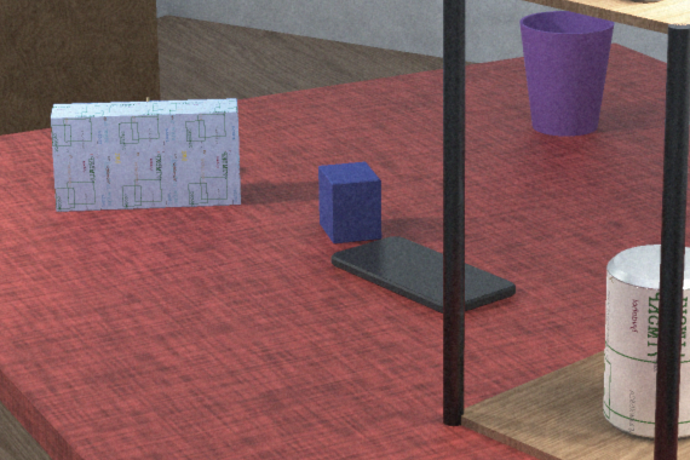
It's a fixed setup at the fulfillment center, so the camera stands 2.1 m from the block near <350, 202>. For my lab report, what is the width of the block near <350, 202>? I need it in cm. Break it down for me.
Distance = 210.0 cm, as given
Endpoints: (320, 202), (380, 202)
Apparent size = 380 − 320 = 60 px
Focal length ≈ 2090 px
True size = distance × apparent size ÷ focal length = 210.0 × 60 ÷ 2090 = 6.0 cm
